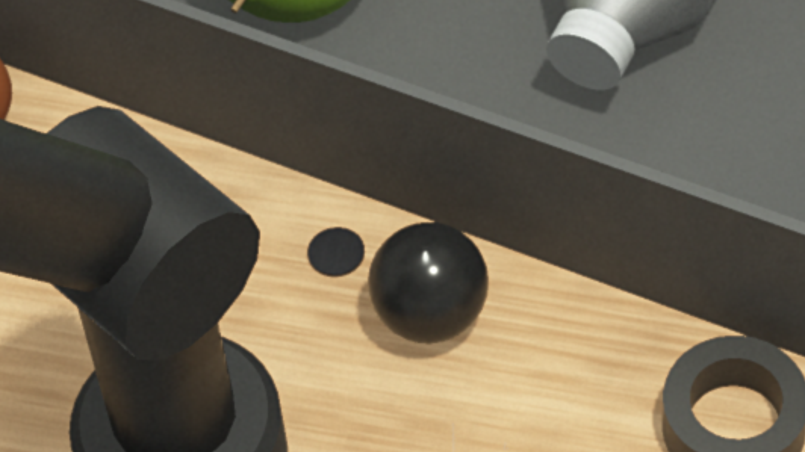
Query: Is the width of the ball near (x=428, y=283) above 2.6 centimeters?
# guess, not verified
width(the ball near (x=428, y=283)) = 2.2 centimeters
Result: Yes
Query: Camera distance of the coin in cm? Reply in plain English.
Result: The range from the camera to the coin is 98.3 centimeters.
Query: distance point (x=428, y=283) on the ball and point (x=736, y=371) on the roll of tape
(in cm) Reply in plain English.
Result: Point (x=428, y=283) on the ball and point (x=736, y=371) on the roll of tape are 11.2 centimeters apart.
